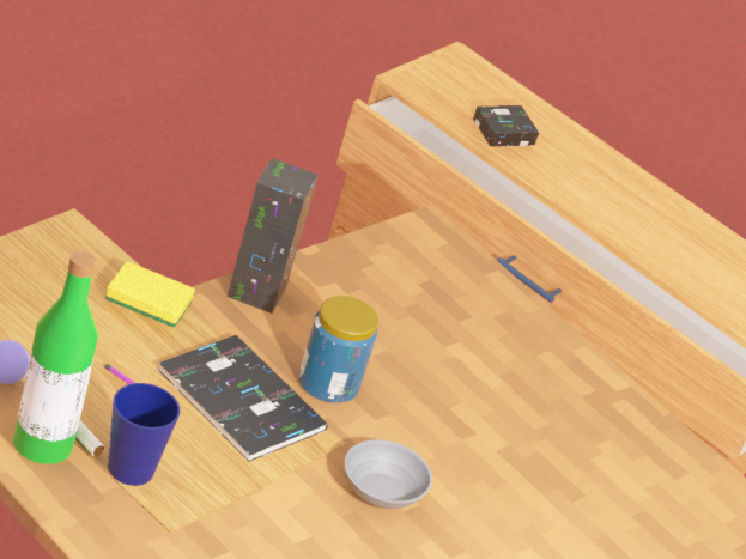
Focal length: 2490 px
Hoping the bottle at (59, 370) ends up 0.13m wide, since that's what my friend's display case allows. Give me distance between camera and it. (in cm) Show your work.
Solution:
Physical span ≈ 7.5 cm
Endpoints: (31, 350), (91, 363)
Span in pixels = sqrt((91 - 31)^2 + (363 - 350)^2) = 61 px
Distance from the camera = focal length * physical span / span in pixels = 2490 * 7.5 / 61 = 306.1 cm
